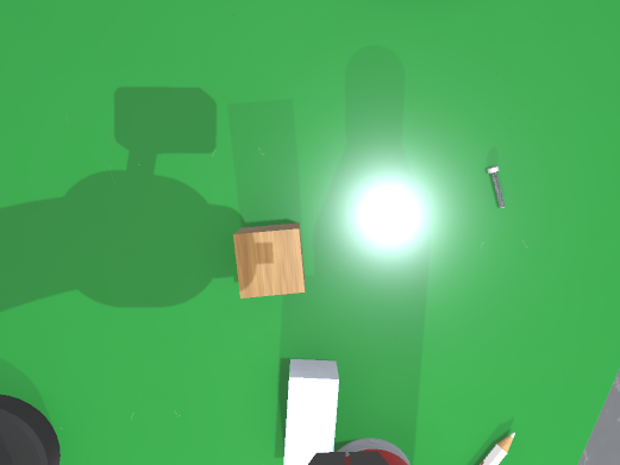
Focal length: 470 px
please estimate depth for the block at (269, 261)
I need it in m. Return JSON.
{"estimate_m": 0.298}
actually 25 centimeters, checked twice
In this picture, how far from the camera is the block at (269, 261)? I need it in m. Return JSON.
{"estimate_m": 0.25}
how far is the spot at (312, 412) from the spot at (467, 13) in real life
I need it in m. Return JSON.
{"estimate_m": 0.243}
